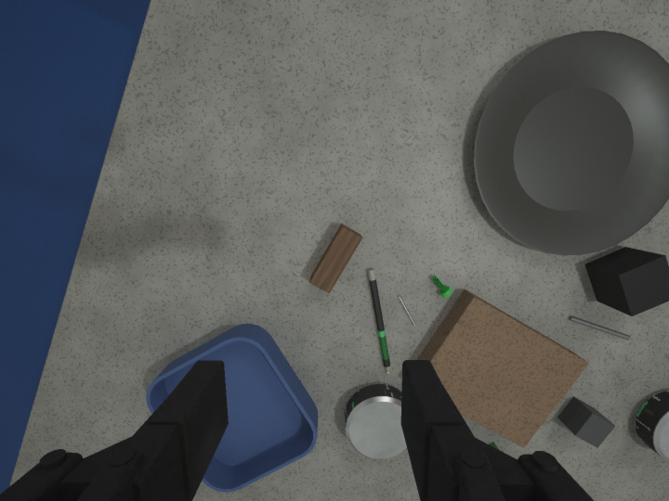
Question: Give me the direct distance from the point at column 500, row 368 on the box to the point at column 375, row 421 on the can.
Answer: roughly 6.2 in

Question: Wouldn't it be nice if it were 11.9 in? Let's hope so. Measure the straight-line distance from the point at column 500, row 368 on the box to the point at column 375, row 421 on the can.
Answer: roughly 6.2 in

